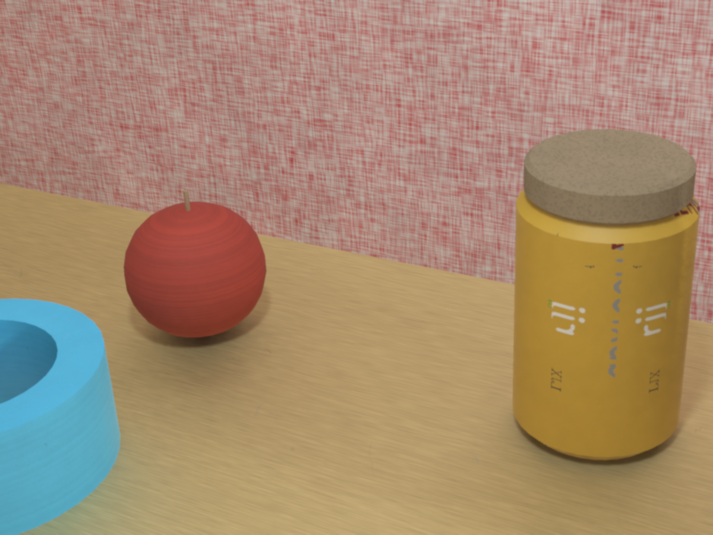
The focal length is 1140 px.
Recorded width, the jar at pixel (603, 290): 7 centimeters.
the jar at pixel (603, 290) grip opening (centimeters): 7
